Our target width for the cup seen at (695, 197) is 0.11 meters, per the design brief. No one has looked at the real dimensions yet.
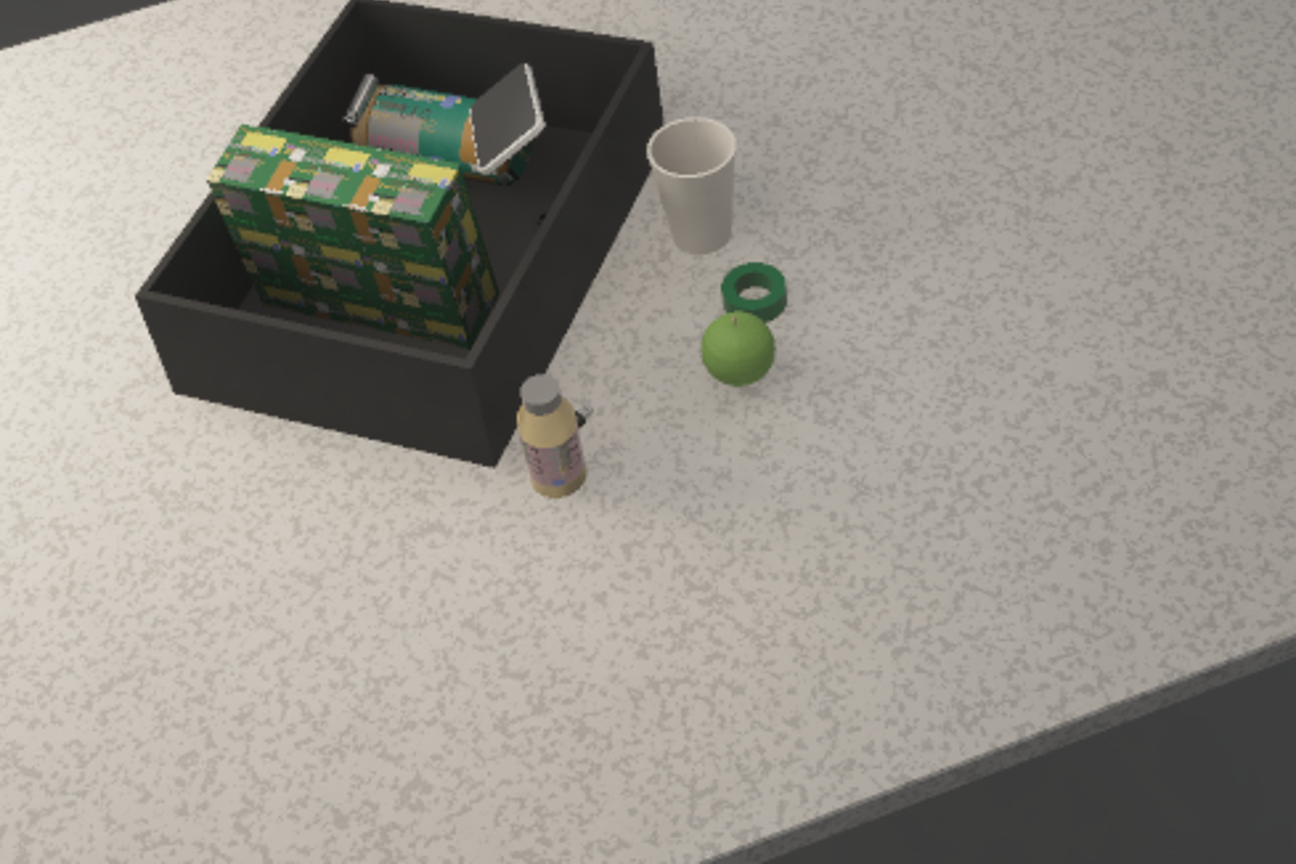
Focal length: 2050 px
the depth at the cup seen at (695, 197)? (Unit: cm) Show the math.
True span ≈ 6.3 cm
Endpoints: (658, 185), (732, 185)
Span in the image = 732 - 658 = 74 px
Depth = focal length · true span / span in the image = 2050 · 6.3 / 74 = 174.5 cm
